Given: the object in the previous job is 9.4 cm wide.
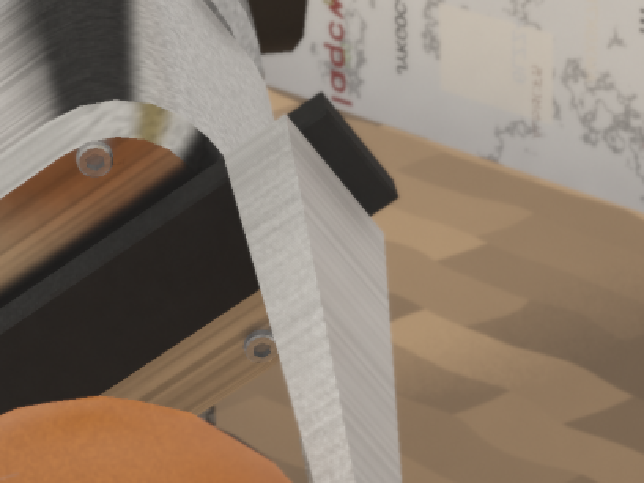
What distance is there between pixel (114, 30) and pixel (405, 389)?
37.8 cm.
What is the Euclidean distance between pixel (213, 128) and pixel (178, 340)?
3 cm.
